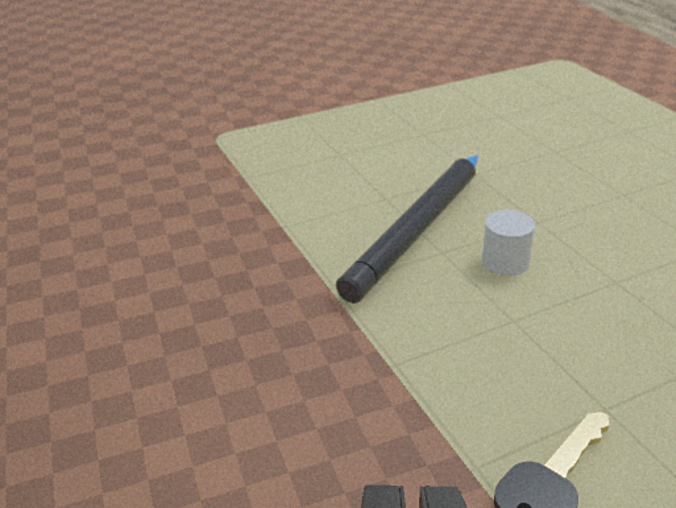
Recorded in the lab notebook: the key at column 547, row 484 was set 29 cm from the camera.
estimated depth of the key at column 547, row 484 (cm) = 29
